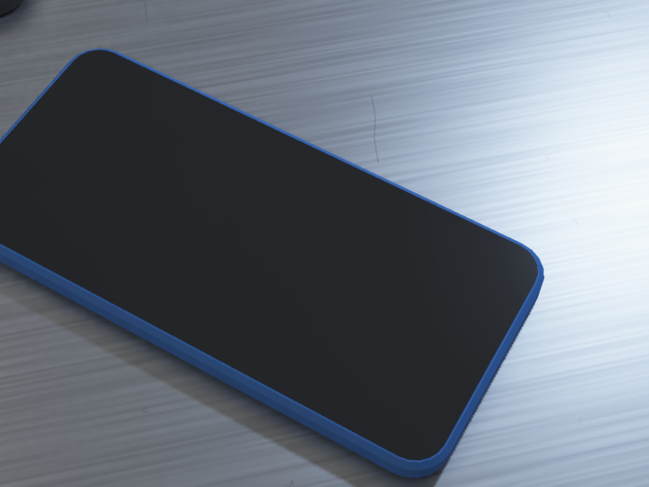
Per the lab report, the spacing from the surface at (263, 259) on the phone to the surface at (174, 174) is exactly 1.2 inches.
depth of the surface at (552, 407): 10.5 inches
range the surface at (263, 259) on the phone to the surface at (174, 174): 1.2 inches
